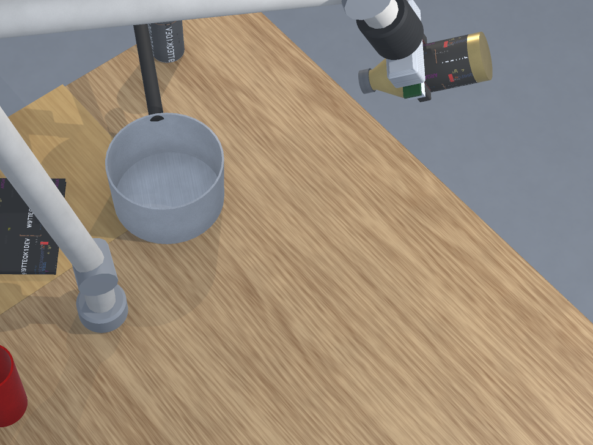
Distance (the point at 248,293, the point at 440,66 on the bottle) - 1.6 feet
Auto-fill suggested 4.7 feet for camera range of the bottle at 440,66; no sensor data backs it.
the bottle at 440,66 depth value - 5 feet
